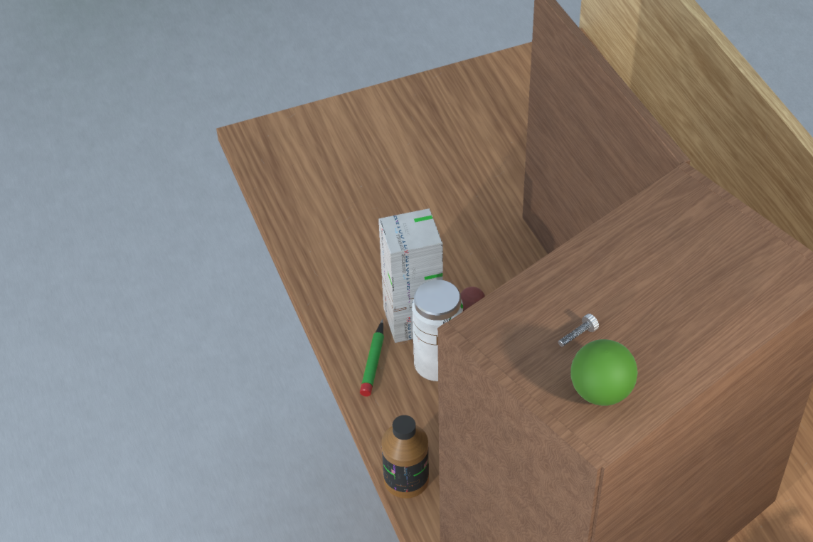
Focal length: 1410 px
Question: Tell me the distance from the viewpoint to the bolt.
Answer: 1.48 m

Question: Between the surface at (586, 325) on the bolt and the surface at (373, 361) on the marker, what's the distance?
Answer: 0.59 m

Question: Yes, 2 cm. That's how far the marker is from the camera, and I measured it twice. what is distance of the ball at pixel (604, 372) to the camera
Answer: 1.38 m

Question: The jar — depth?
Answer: 1.91 m

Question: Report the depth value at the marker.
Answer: It looks closer to 2.01 m, so I'd double-check that 2 cm.

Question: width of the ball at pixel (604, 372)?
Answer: 0.06 m

